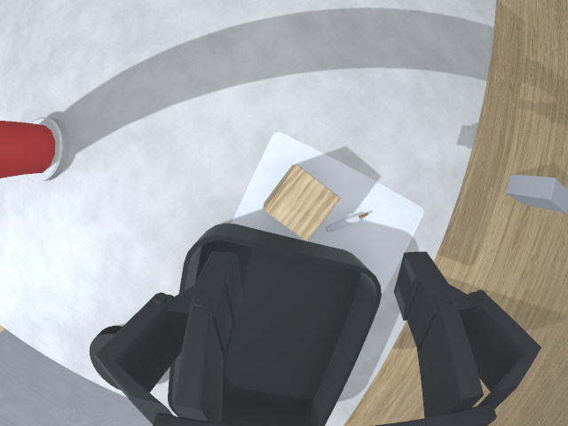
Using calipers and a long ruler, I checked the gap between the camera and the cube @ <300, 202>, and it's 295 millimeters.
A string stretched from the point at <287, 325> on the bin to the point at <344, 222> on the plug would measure 156 millimeters.
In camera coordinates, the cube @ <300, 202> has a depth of 295 millimeters.
